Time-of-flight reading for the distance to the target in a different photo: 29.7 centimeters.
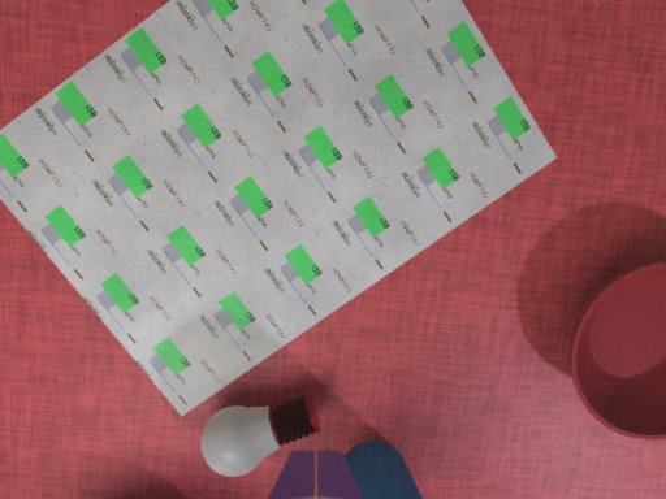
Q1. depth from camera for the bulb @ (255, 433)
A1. Estimated at 32.6 centimeters.

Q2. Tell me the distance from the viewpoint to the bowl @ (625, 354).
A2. It's roughly 35.9 centimeters from the lens.

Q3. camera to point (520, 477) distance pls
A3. It's roughly 37.8 centimeters from the lens.

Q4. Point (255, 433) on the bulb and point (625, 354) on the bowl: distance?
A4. That's roughly 24.9 centimeters.

